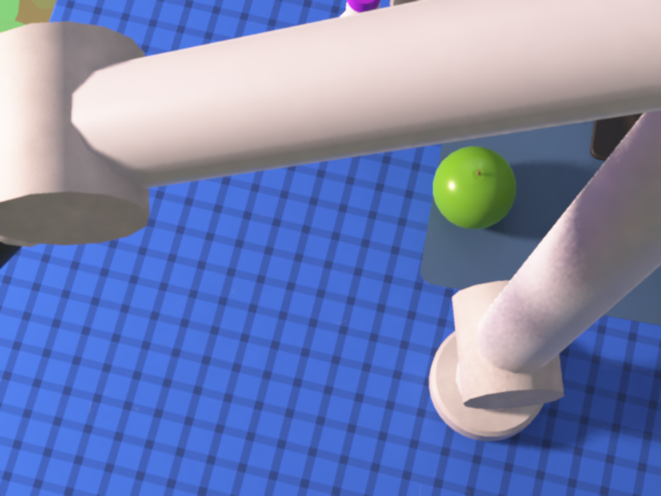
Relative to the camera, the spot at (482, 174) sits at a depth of 1211 mm.
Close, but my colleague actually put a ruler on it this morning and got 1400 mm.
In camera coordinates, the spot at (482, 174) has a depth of 1400 mm.
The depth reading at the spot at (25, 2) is 2635 mm.
